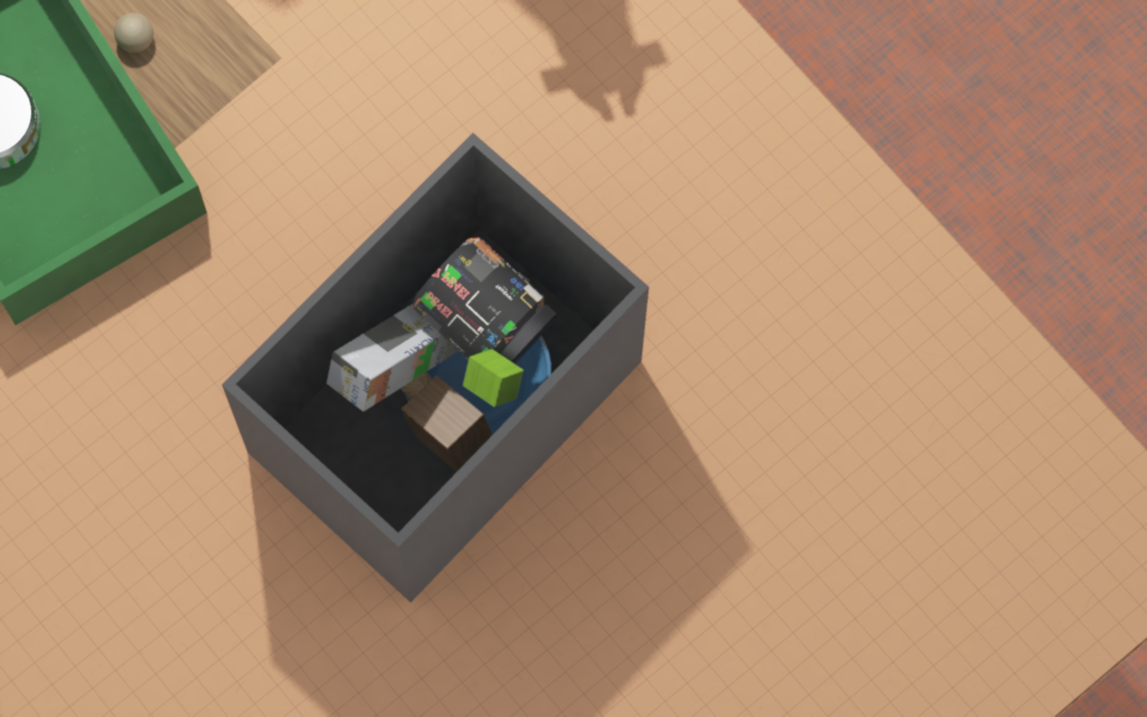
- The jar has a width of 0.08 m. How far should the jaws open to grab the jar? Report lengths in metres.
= 0.08
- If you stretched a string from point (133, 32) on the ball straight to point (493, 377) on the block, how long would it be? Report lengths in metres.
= 0.42
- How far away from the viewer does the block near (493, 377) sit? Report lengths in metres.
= 2
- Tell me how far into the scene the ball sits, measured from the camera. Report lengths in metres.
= 2.2
